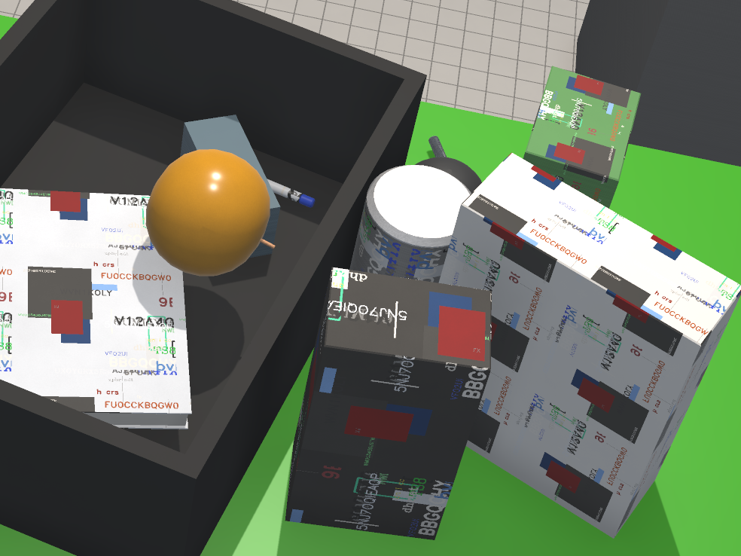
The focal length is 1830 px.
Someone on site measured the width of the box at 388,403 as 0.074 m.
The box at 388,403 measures 0.074 m across.
